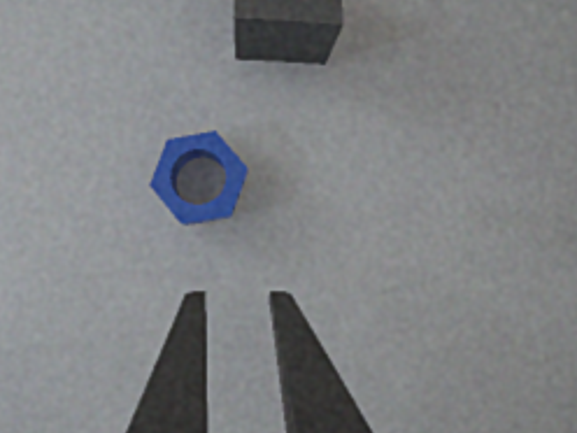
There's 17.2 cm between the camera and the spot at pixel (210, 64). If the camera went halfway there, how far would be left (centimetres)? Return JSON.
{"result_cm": 8.6}

